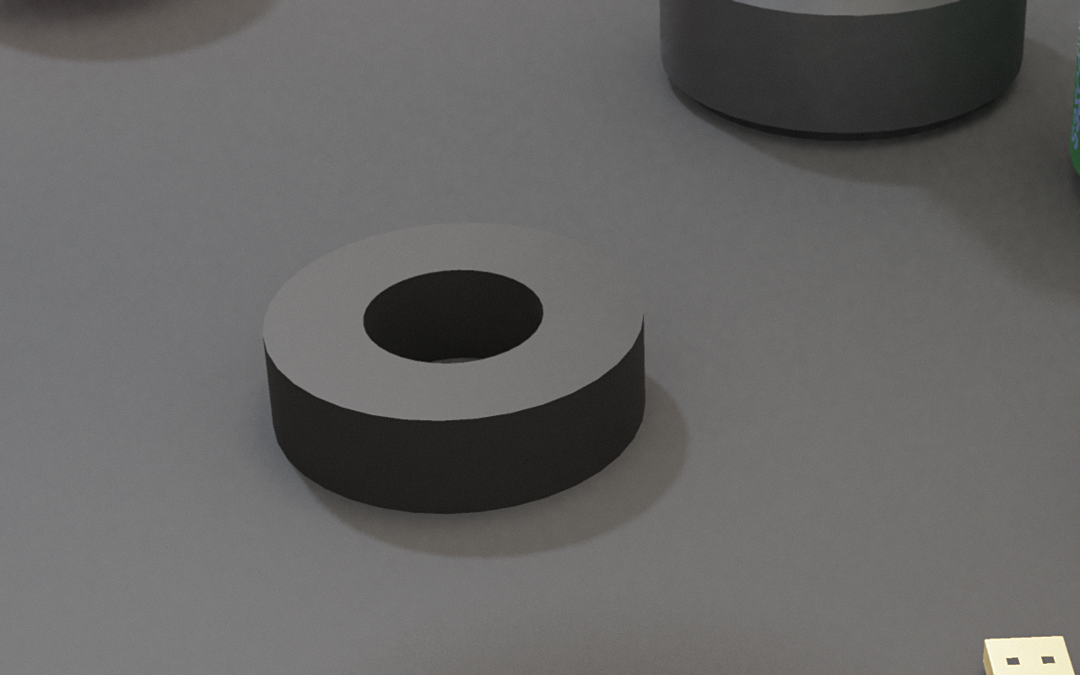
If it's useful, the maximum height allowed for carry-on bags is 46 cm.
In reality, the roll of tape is 7 cm wide.
